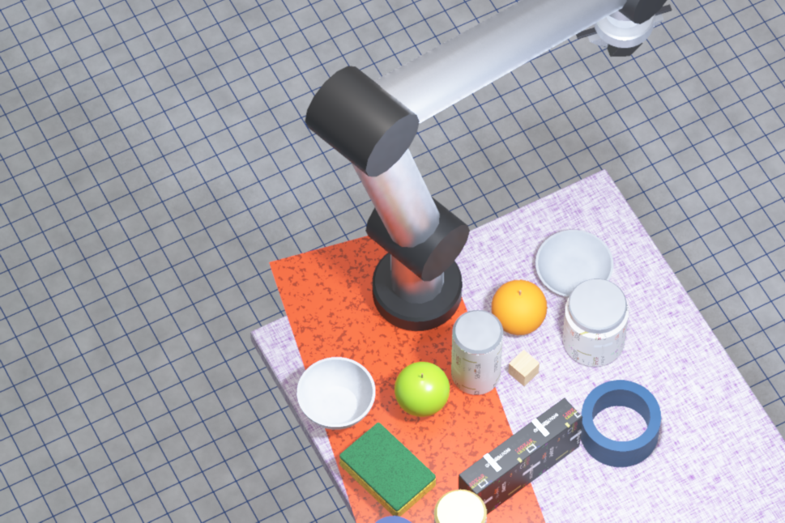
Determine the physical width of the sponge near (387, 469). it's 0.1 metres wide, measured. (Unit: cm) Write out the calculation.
Real size = 10.0 cm (from the question)
There's nothing to calculate: the width is 10.0 cm.
